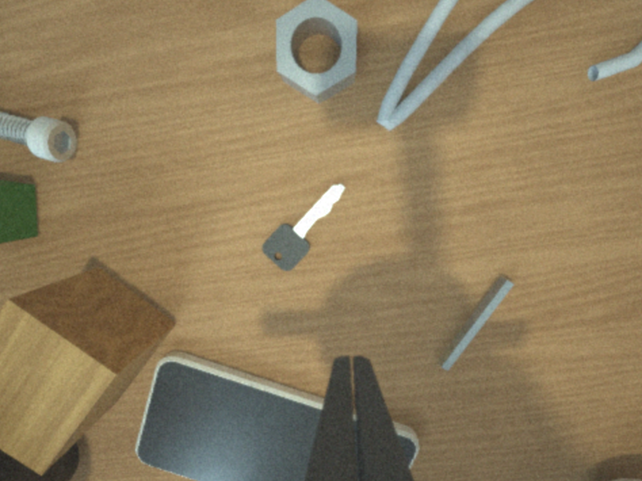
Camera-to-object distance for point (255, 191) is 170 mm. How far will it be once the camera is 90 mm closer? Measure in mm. 80
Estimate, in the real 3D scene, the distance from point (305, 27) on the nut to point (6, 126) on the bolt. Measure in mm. 138
